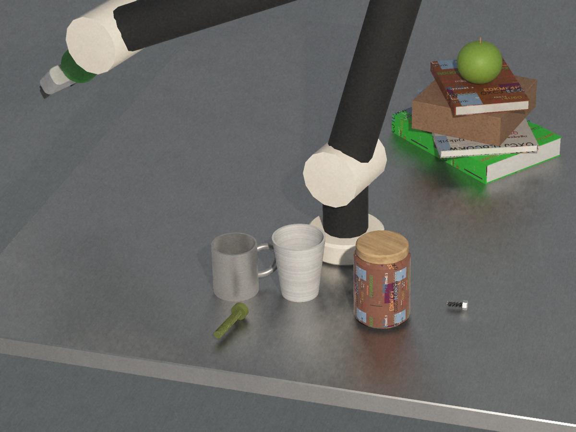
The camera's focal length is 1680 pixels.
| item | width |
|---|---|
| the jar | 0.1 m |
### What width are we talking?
0.1 m

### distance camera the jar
Approximately 2.97 m

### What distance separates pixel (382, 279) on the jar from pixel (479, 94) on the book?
Approximately 0.71 m

